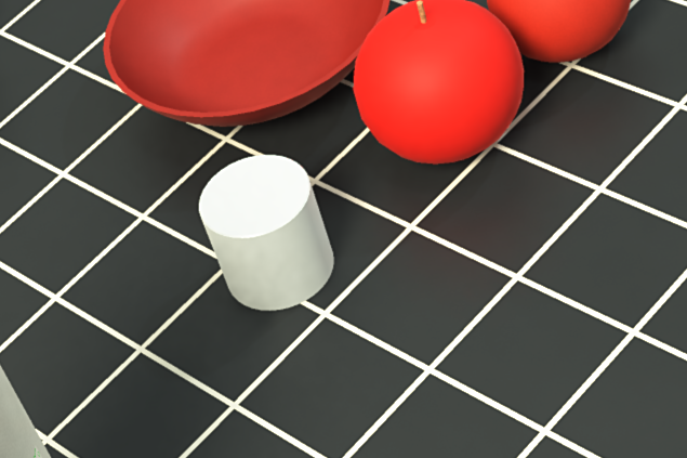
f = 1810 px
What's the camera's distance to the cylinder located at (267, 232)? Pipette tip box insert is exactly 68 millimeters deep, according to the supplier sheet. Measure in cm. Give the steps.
Physical size ≈ 4.5 cm
Endpoints: (214, 250), (319, 215)
Size in the image = sqrt((319 - 214)^2 + (250 - 215)^2) = 111 px
Distance = focal length * physical size / size in the image = 1810 * 4.5 / 111 = 73.4 cm
